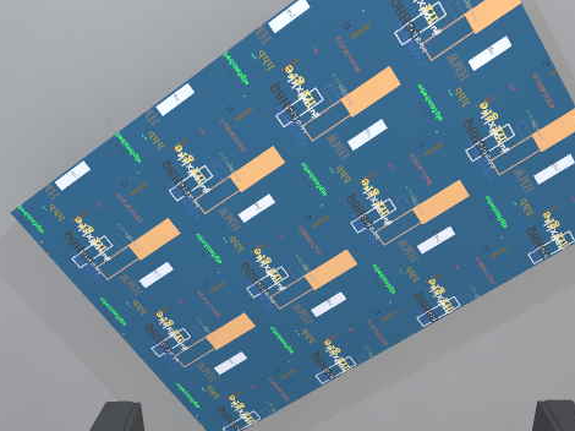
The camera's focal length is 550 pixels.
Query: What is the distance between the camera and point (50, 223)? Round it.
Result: 23 centimeters
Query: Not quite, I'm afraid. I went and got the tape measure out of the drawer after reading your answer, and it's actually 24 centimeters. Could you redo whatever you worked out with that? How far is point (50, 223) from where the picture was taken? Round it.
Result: 24 centimeters
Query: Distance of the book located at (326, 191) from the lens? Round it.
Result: 23 centimeters
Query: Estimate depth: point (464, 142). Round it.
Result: 22 centimeters
